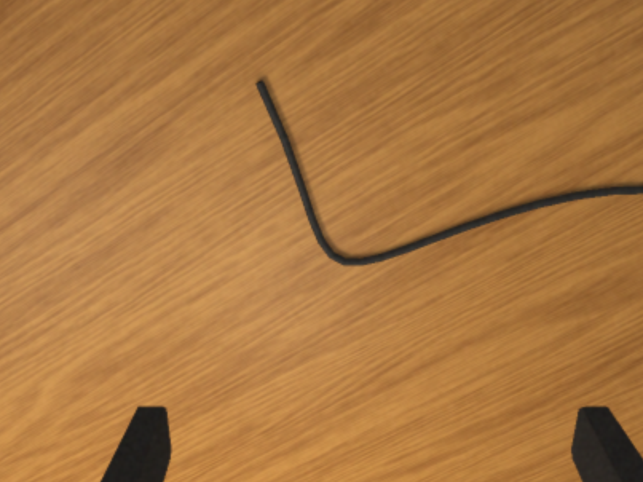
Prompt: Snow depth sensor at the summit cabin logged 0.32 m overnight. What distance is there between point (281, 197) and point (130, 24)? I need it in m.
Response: ~0.123 m

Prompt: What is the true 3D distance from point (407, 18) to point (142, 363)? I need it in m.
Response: ~0.274 m

